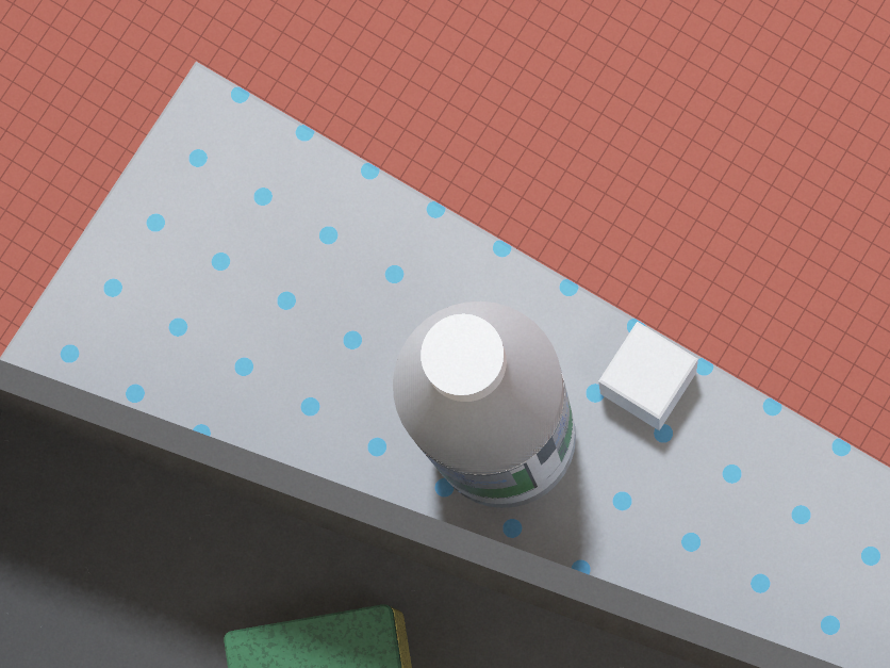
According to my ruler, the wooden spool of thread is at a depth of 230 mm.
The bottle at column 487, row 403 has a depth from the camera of 647 mm.
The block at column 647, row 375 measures 34 mm across.
